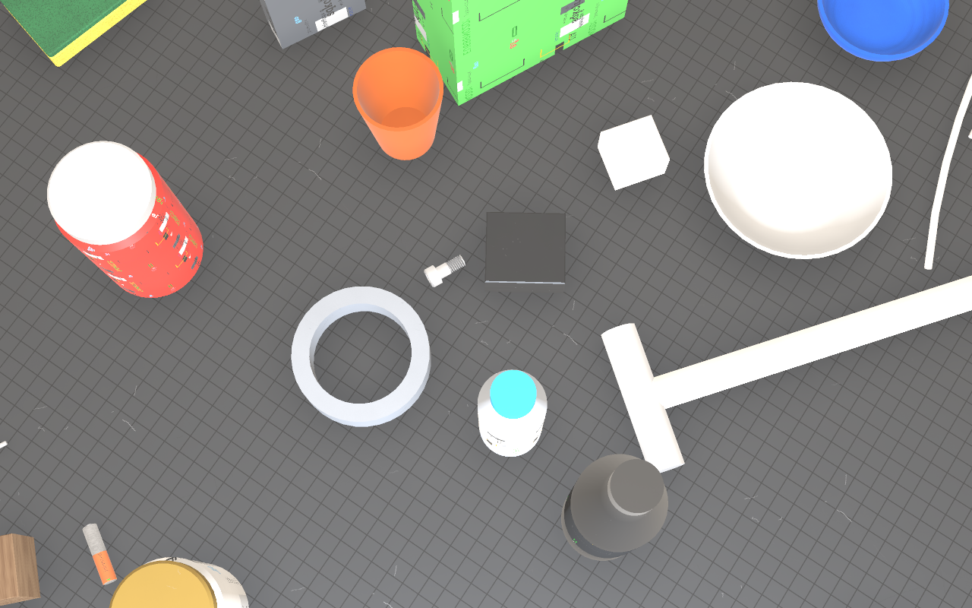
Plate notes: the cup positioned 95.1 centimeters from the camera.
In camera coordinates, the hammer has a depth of 88.9 centimeters.
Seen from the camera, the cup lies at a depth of 95.1 centimeters.
